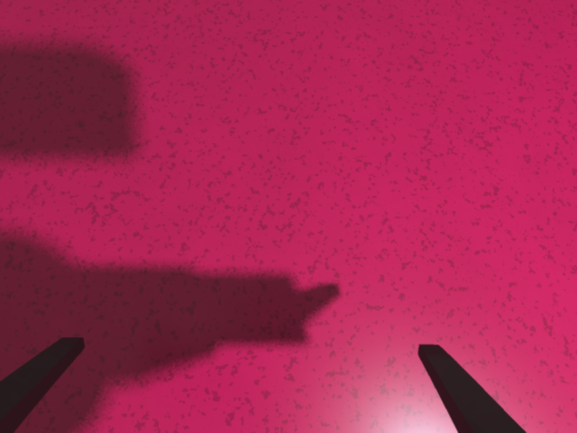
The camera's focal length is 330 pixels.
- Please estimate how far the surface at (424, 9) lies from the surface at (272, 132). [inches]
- 4.9 inches
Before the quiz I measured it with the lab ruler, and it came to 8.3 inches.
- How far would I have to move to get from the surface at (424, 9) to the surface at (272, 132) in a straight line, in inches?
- 8.3 inches
